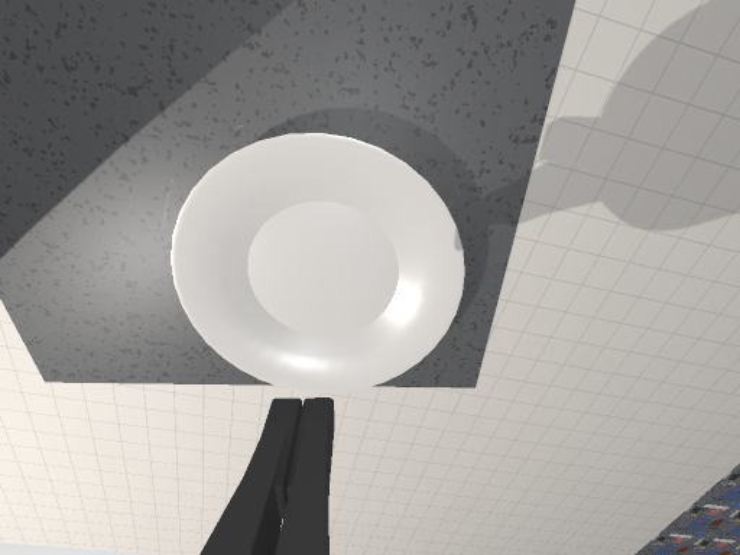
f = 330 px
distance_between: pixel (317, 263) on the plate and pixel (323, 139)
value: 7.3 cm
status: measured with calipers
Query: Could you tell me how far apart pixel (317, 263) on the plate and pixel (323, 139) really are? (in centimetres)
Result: 7.3 cm
